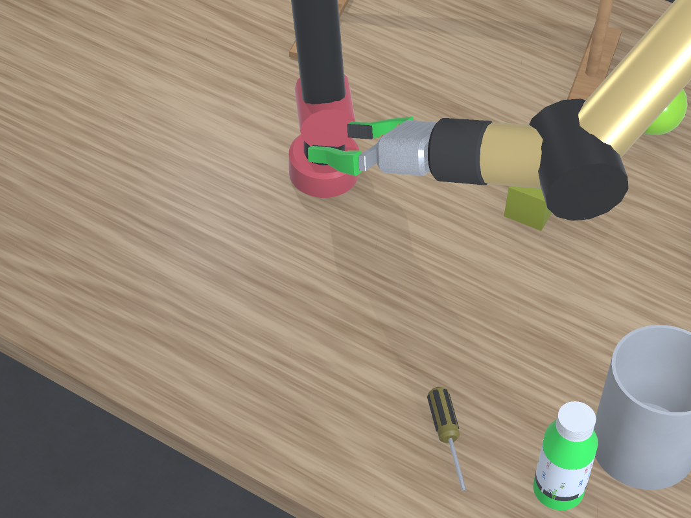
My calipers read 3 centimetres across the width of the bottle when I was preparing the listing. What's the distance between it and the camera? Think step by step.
Real size ≈ 3.0 cm (given)
Edge pixels: (541, 449), (593, 462)
Size in pixels = √((593 − 541)² + (462 − 449)²) = 54 px
Focal length ≈ 1500 px
Distance = focal length × real size / size in pixels = 1500 × 3.0 / 54 = 83.3 cm
